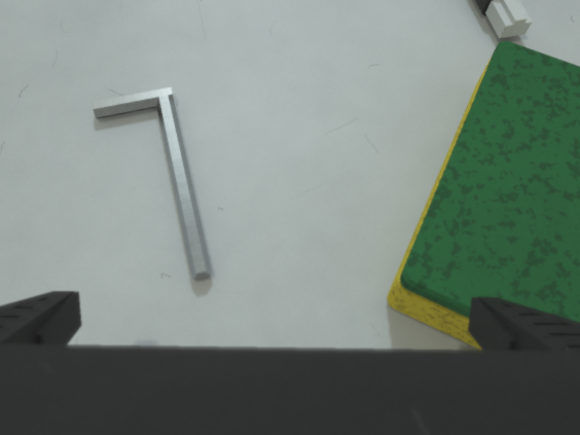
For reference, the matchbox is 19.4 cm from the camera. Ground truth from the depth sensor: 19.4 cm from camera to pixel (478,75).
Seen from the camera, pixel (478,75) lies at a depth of 19.4 cm.
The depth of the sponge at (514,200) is 14.5 cm.
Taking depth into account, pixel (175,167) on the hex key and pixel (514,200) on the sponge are 9.9 cm apart.
